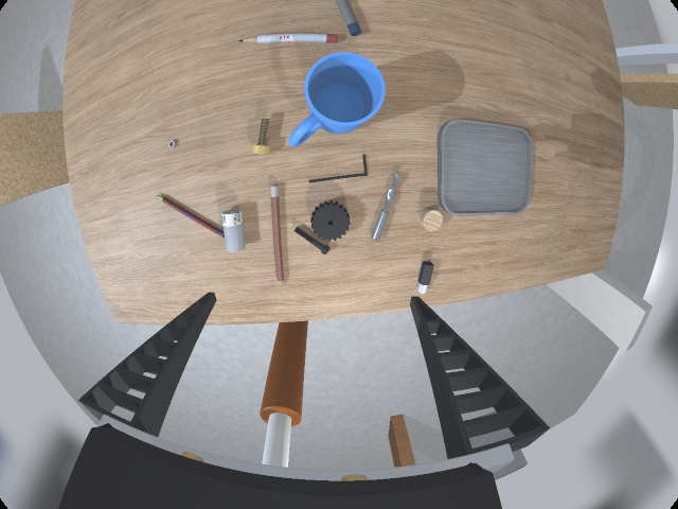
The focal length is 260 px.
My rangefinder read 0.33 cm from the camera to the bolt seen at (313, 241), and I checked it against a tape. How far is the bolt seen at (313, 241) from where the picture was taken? About 0.33 m, going by the photo. Is 0.33 cm a typo?
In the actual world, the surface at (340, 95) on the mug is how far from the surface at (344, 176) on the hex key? 0.1 m.
